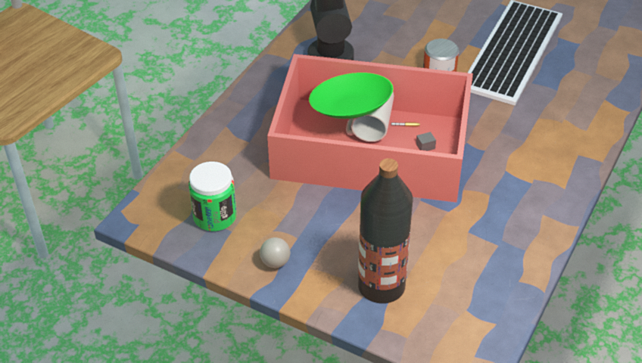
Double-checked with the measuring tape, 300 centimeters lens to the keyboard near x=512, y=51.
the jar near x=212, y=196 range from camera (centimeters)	244
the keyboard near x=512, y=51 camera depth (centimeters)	300
